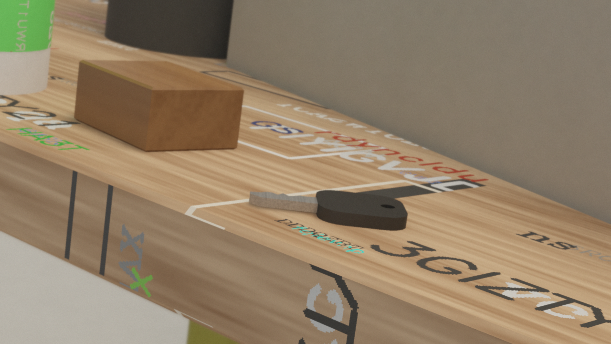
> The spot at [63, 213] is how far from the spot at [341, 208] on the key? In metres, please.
0.084
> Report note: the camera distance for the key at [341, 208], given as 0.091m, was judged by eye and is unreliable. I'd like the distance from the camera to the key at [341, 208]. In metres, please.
0.361
